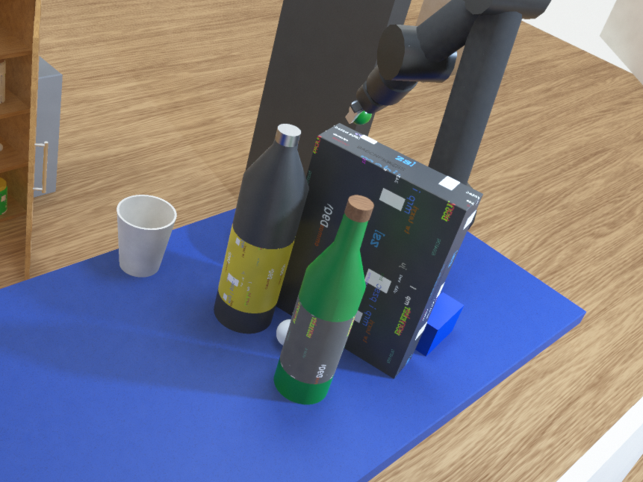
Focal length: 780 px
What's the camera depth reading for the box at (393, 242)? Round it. Roughly 103 cm
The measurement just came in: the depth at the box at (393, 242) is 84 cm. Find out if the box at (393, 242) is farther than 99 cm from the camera Nope
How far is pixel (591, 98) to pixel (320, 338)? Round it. Roughly 343 cm
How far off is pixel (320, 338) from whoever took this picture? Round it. Roughly 79 cm
